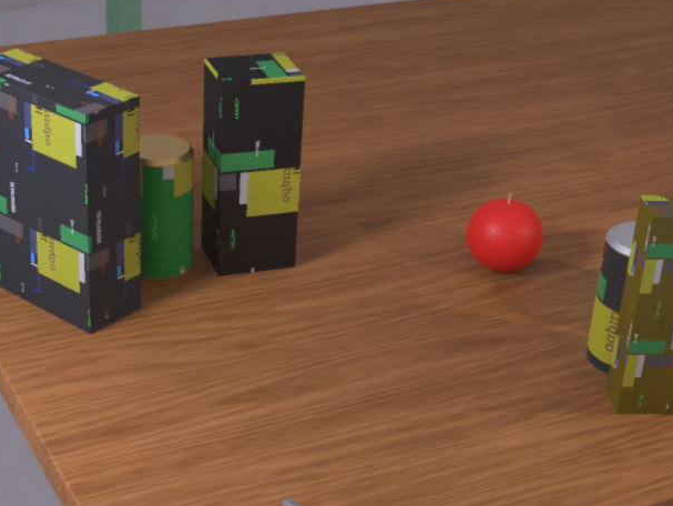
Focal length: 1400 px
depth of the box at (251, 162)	49 inches
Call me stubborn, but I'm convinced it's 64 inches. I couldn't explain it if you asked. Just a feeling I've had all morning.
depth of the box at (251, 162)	49 inches
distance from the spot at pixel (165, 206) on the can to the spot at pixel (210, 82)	5 inches
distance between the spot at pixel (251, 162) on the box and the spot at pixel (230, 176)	1 inch
